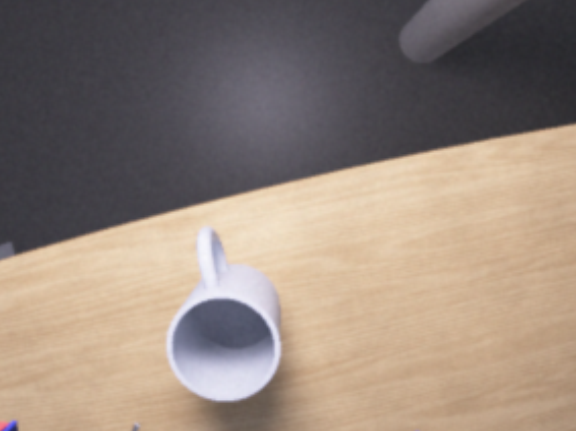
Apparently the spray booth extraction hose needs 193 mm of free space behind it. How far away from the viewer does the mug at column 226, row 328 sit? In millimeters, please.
About 440 mm.
